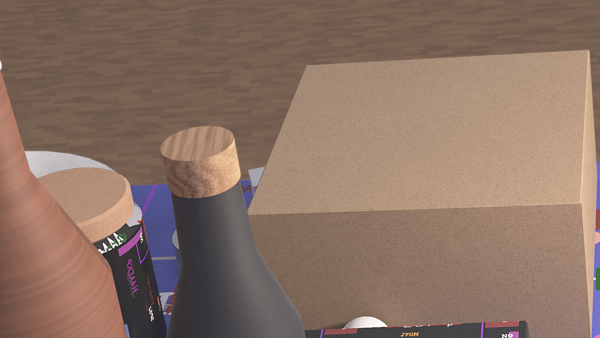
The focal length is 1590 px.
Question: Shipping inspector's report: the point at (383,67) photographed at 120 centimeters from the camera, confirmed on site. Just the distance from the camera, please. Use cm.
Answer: 120 centimeters

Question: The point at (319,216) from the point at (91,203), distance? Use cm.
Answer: 15.1 centimeters

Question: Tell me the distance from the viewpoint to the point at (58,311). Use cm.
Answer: 73 centimeters

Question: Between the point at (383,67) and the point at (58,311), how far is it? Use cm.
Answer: 52 centimeters

